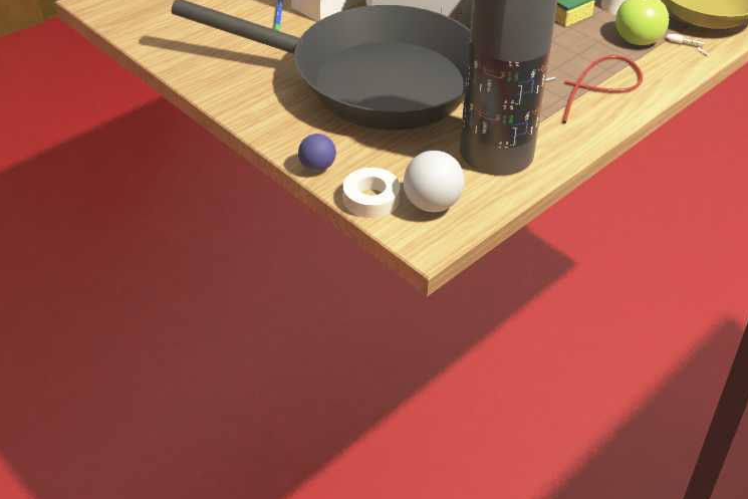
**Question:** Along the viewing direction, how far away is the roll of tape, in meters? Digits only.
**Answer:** 1.069

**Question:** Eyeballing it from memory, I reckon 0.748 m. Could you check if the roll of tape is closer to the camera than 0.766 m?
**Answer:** No

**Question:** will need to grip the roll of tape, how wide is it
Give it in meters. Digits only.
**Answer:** 0.059

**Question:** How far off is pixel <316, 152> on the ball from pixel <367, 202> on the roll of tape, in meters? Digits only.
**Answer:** 0.087

